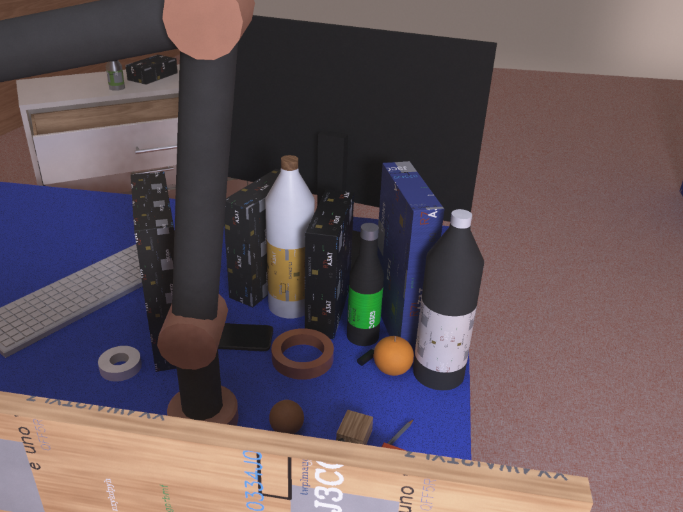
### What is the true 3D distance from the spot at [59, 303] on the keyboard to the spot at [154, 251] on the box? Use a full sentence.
Measured in 3D, the distance from the spot at [59, 303] on the keyboard to the spot at [154, 251] on the box is 37.1cm.

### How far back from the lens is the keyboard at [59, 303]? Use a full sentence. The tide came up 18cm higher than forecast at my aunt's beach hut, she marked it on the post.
The range from the camera to the keyboard at [59, 303] is 125.8cm.

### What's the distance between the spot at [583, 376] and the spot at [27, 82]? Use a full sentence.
A straight line from the spot at [583, 376] to the spot at [27, 82] would be 202.6cm long.

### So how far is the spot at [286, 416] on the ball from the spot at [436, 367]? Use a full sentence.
The direct distance between the spot at [286, 416] on the ball and the spot at [436, 367] works out to 26.6cm.

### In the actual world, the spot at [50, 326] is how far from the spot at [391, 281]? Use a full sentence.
In the real scene, the spot at [50, 326] and the spot at [391, 281] are separated by 62.6cm, point to point.

